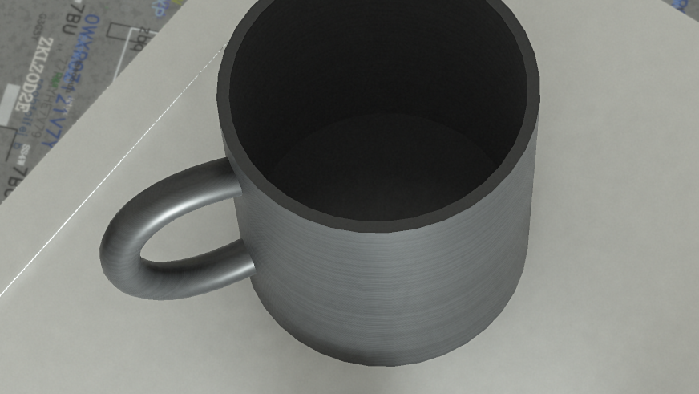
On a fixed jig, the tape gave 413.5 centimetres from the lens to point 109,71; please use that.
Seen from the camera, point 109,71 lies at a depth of 413.5 centimetres.
